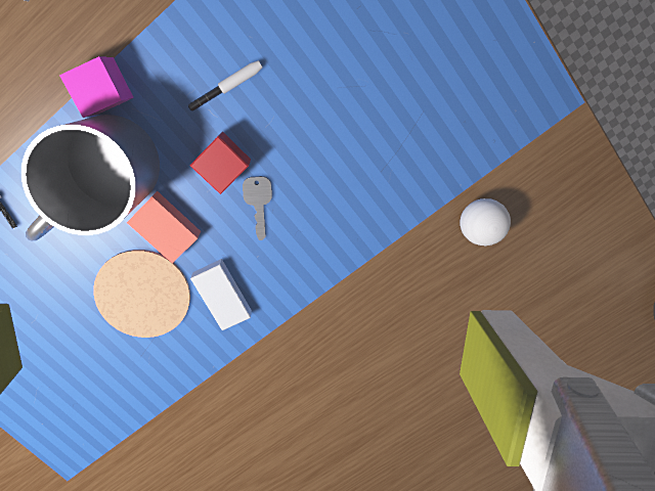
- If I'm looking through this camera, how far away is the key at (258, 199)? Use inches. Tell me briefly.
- About 16.9 inches from the camera.
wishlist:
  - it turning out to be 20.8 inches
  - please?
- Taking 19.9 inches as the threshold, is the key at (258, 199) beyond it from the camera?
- no
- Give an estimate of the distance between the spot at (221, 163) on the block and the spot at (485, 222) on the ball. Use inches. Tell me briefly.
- Around 8.5 inches, point to point.
